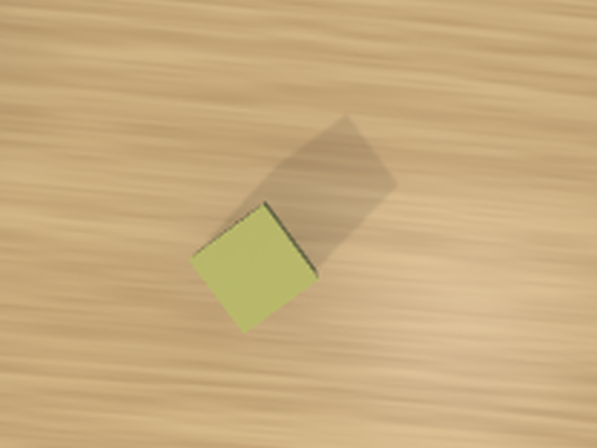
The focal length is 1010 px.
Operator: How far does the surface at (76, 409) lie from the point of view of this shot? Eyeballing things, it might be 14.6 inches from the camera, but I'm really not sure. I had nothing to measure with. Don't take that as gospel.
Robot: around 10.6 inches
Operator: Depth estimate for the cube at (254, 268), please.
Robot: around 9.6 inches
